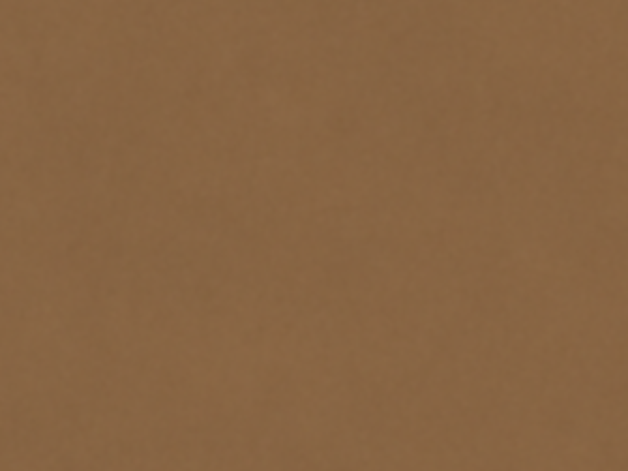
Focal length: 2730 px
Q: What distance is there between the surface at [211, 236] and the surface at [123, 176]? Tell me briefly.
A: The distance from the surface at [211, 236] to the surface at [123, 176] is 1.2 inches.
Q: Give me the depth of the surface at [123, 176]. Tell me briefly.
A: The surface at [123, 176] is at a depth of 31.1 inches.
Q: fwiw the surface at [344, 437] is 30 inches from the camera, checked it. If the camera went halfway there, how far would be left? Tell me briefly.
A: It works out to 15 inches.
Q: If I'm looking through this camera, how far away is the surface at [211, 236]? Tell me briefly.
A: The surface at [211, 236] sits 29 inches from the camera.
